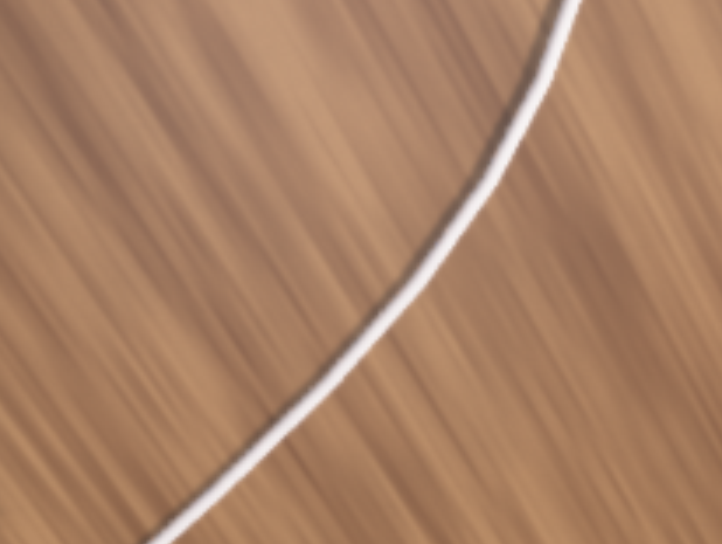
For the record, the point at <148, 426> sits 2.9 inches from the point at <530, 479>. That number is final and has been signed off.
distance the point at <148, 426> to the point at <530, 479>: 2.9 inches.
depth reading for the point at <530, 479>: 10 inches.
